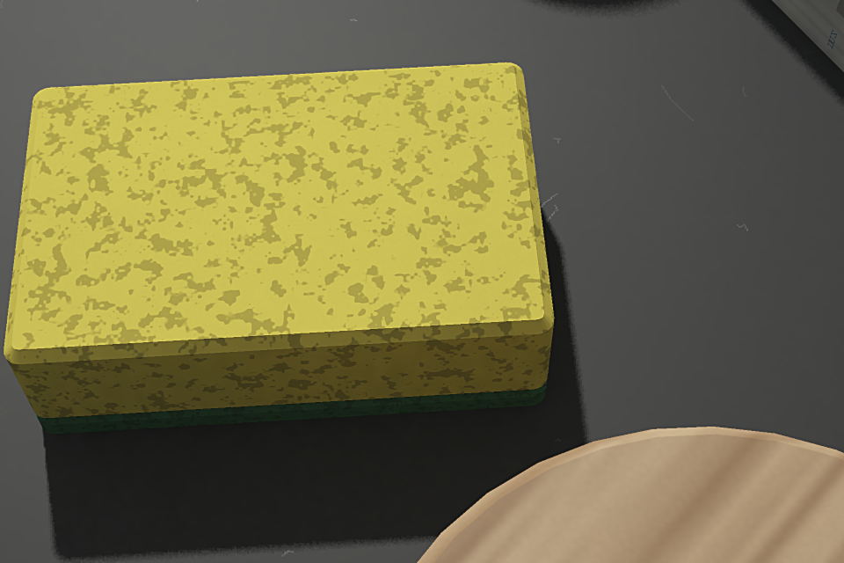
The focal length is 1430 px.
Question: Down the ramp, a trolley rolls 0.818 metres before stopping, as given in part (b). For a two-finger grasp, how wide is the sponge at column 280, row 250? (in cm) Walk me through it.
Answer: Depth: about 29.5 cm
Endpoints: (263, 76), (283, 420)
Size in pixels = sqrt((283 - 263)^2 + (420 - 76)^2) = 345 px
Real size = depth * size in pixels / focal length = 29.5 * 345 / 1430 = 7.1 cm
